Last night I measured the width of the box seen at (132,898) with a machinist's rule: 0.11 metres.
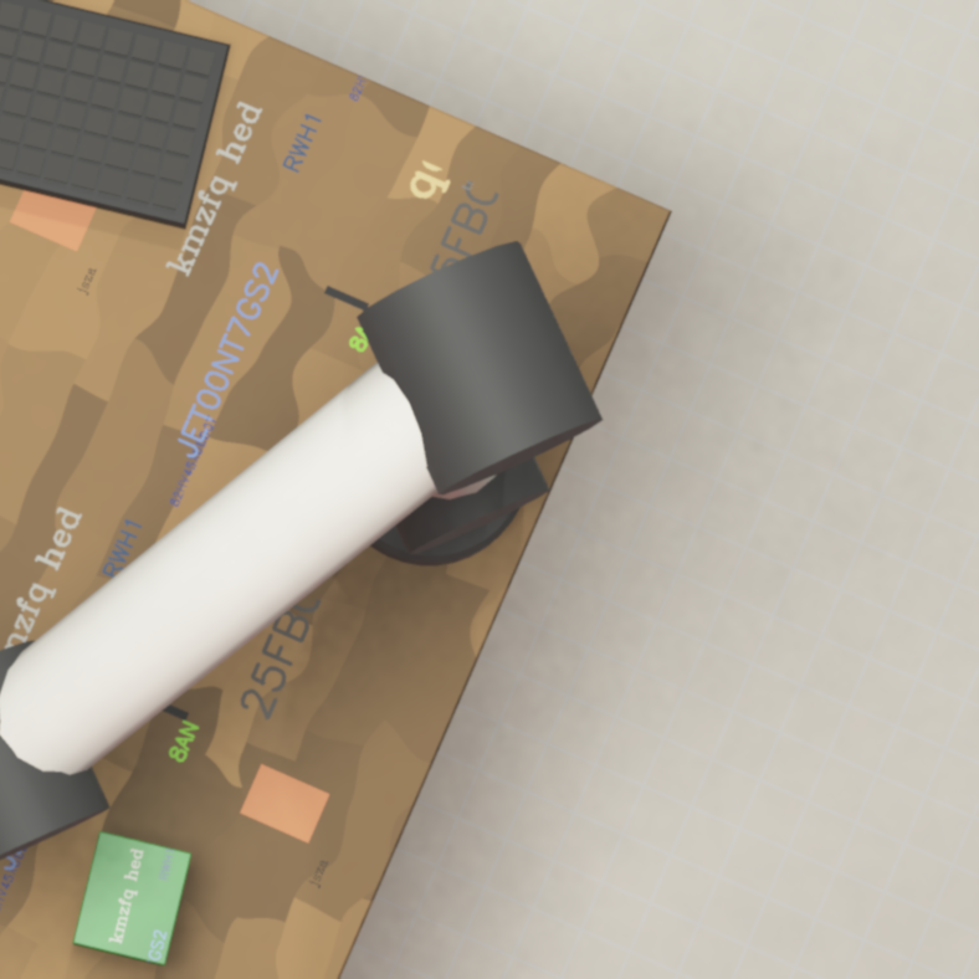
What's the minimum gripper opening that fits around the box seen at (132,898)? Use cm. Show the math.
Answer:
True size ~ 11.0 cm, as given
There's nothing to calculate: the width is 11.0 cm.
